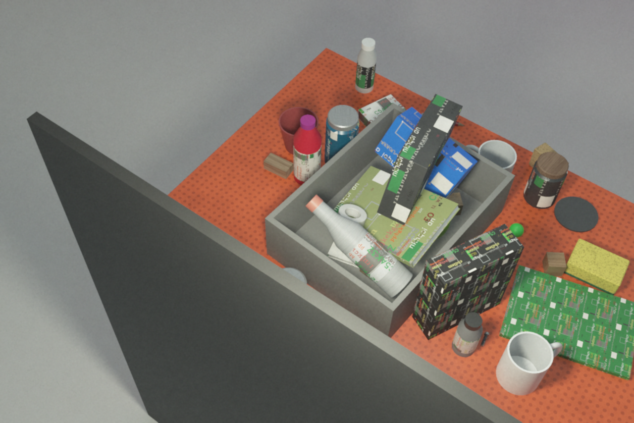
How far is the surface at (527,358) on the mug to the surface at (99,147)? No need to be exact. Roughly 6 feet.
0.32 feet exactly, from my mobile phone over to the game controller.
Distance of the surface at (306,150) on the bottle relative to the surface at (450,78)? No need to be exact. Roughly 5 feet.
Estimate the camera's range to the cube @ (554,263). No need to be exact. Roughly 5 feet.
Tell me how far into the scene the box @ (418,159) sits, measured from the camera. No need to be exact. Roughly 4 feet.
